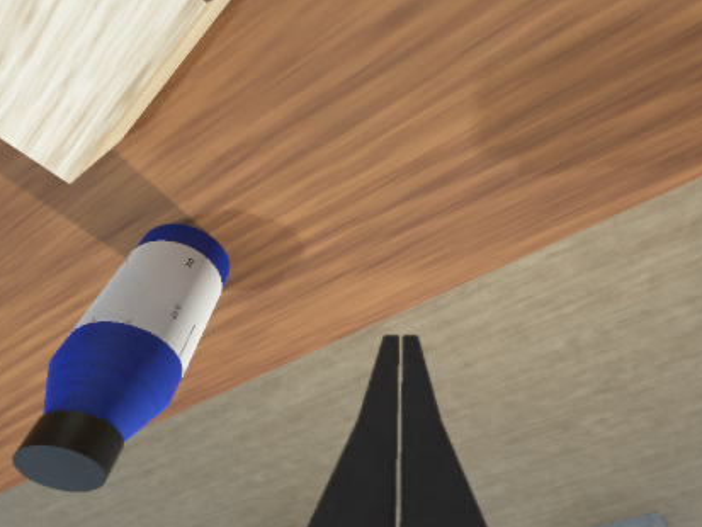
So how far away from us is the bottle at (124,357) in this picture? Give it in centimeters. 19
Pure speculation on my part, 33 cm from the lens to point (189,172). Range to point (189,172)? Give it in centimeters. 23.3
